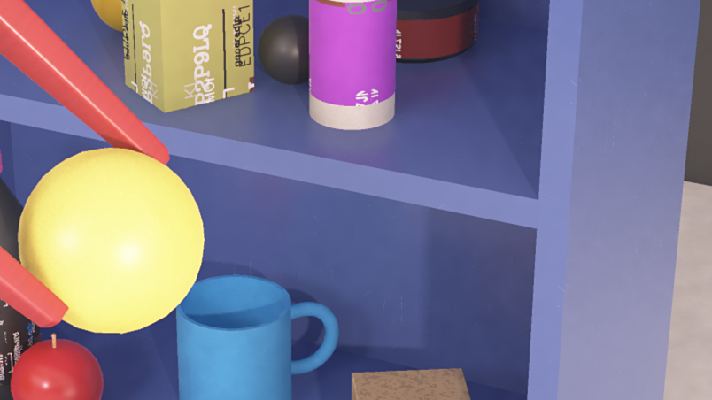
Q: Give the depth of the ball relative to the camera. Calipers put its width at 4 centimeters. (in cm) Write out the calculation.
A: Physical span = 4.0 cm (your figure)
Opposite edges: (47, 287), (185, 185)
Apparent span = √((185 − 47)² + (287 − 185)²) = 172 px
Focal length ≈ 2050 px
Depth = focal length × physical span ÷ apparent span = 2050 × 4.0 ÷ 172 = 47.7 cm
